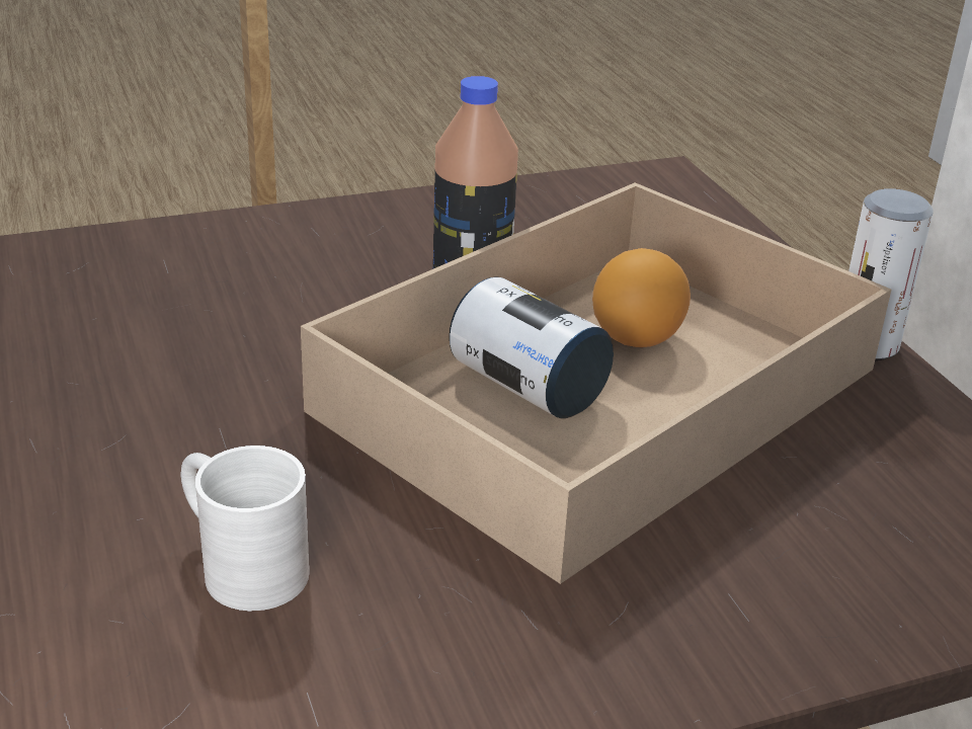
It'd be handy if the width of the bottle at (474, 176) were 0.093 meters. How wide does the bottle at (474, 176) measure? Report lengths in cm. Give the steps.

Depth: about 108.5 cm
Endpoints: (434, 172), (516, 173)
Size in the image = sqrt((516 - 434)^2 + (173 - 172)^2) = 82 px
Focal length: about 1320 px
Real size = depth * size in the image / focal length = 108.5 * 82 / 1320 = 6.7 cm
